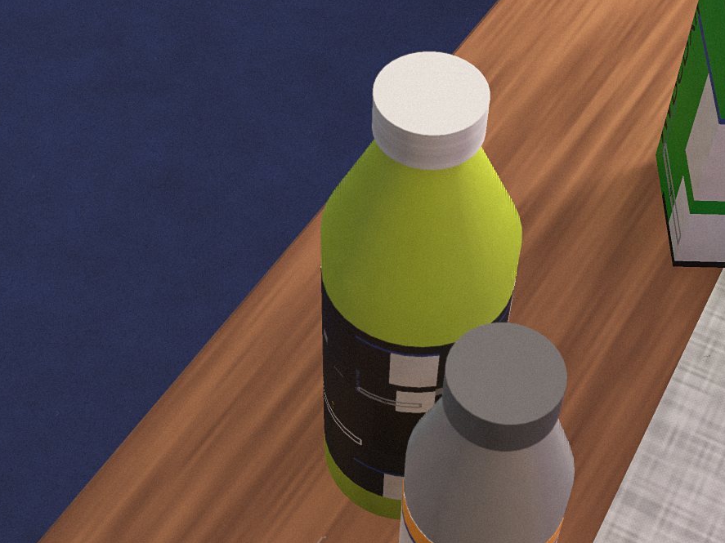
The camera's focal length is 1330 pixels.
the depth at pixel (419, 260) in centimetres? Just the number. 36.1
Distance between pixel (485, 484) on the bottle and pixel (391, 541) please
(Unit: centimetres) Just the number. 13
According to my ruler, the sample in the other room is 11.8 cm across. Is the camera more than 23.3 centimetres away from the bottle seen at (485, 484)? Yep.
